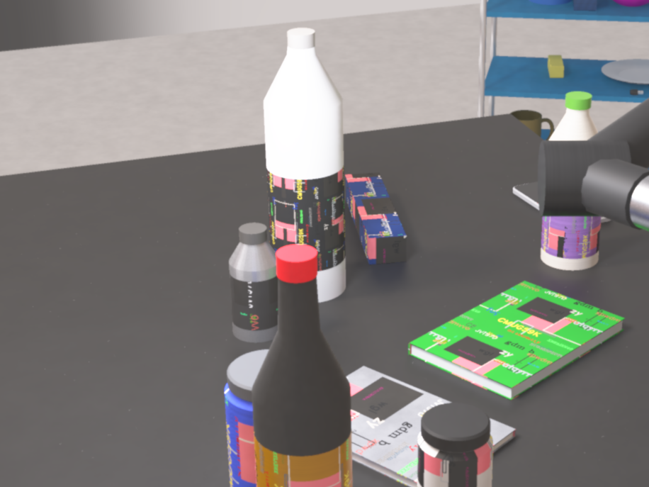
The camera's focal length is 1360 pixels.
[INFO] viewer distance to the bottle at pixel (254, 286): 146.4 centimetres
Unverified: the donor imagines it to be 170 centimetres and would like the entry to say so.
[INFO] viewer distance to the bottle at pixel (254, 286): 146.4 centimetres
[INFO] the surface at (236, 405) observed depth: 114.1 centimetres
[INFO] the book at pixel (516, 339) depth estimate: 145.7 centimetres
